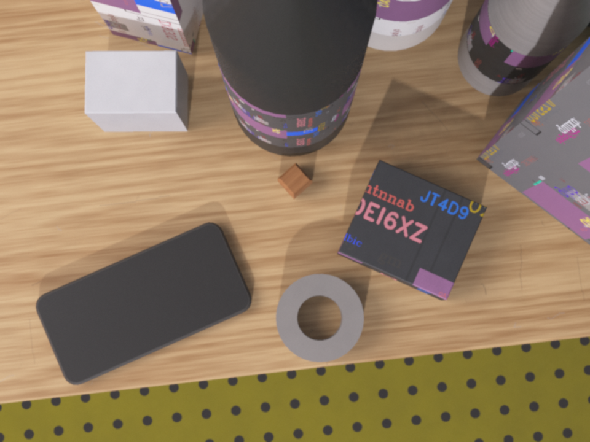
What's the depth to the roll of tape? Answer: About 69.3 centimeters
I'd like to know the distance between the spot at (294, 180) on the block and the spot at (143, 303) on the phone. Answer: About 13.9 centimeters
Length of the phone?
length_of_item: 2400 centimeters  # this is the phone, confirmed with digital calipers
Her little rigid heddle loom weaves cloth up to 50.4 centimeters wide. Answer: It looks closer to 14.4 centimeters, so I'd double-check that 2400 centimeters.
